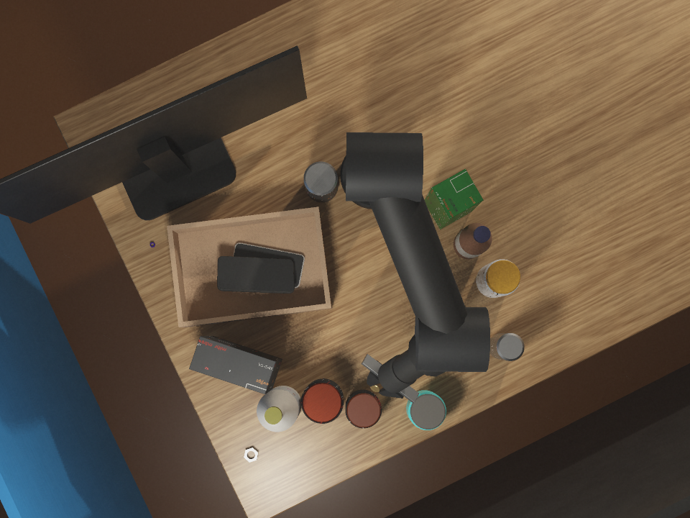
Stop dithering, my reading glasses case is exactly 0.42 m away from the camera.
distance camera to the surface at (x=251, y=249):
2.2 m
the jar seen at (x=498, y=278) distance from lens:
2 m
